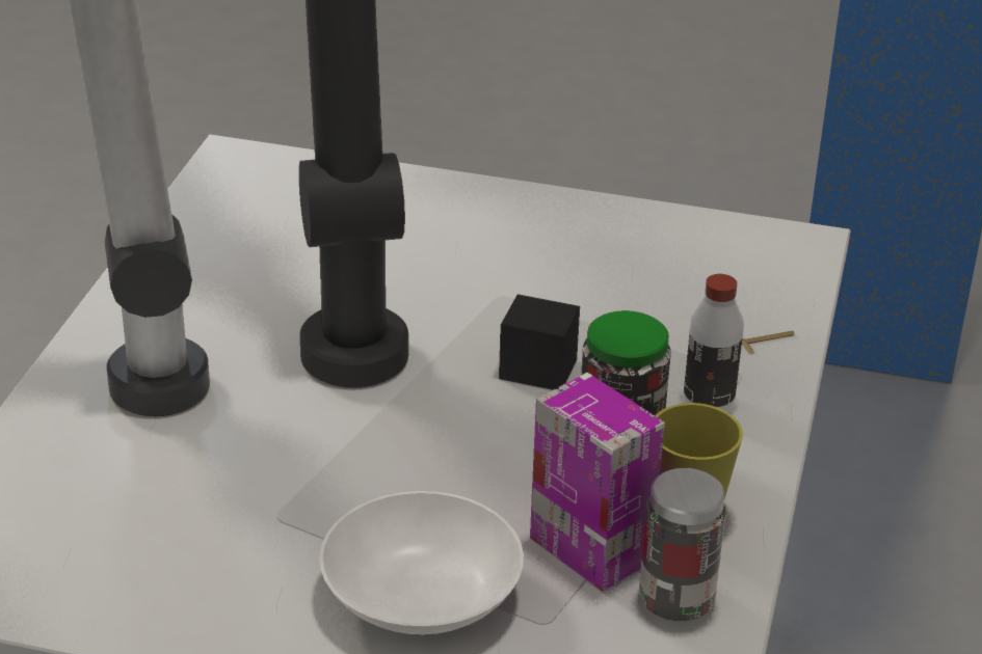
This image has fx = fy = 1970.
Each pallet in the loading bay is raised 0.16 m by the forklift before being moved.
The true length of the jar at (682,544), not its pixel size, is 0.13 m.
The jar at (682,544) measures 0.07 m across.
